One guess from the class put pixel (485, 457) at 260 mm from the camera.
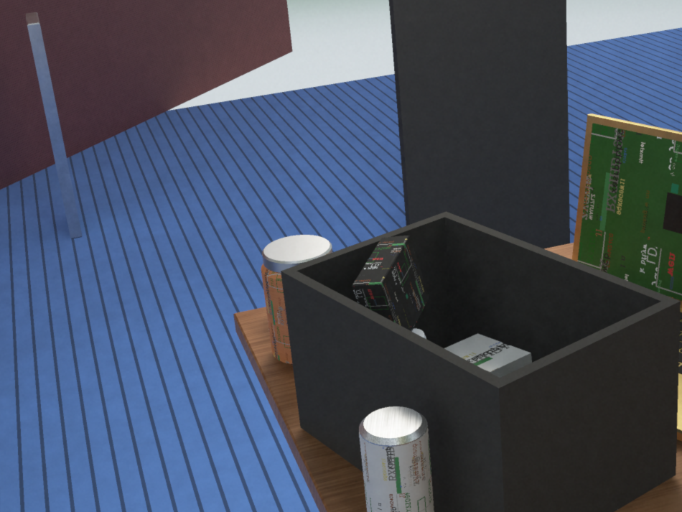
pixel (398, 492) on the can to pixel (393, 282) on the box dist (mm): 226
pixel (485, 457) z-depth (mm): 866
